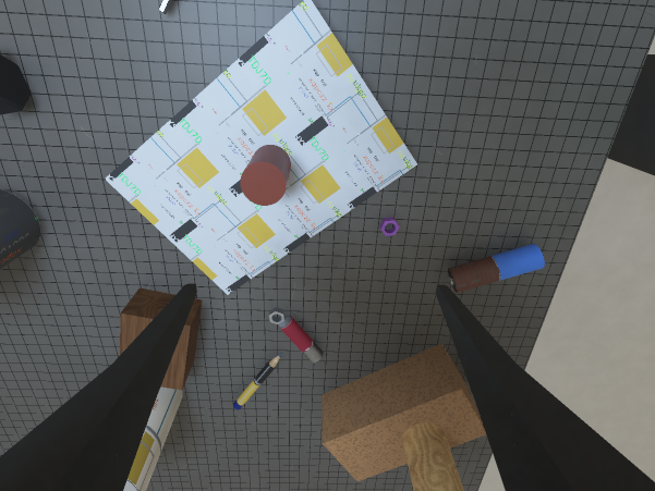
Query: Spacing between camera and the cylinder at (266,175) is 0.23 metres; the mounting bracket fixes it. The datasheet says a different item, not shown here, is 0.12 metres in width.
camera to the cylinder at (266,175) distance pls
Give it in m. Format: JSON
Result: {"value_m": 0.23}
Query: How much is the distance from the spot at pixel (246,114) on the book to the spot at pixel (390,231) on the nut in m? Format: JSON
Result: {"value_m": 0.142}
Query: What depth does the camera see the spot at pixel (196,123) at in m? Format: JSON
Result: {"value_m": 0.26}
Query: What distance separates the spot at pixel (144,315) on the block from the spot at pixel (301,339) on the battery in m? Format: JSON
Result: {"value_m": 0.134}
